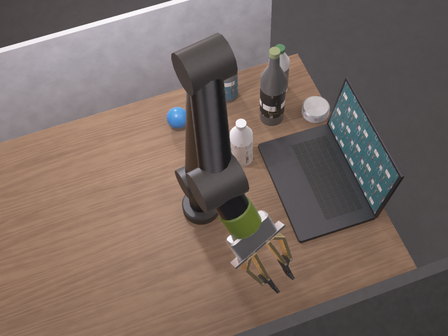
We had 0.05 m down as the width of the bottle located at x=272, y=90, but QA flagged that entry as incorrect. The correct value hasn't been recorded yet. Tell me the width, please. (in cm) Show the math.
Depth ≈ 178.7 cm
Edges: (260, 85), (285, 87)
Apparent size = sqrt((285 - 260)^2 + (87 - 85)^2) = 25 px
Focal length ≈ 620 px
Actual size = depth * apparent size / focal length = 178.7 * 25 / 620 = 7.2 cm
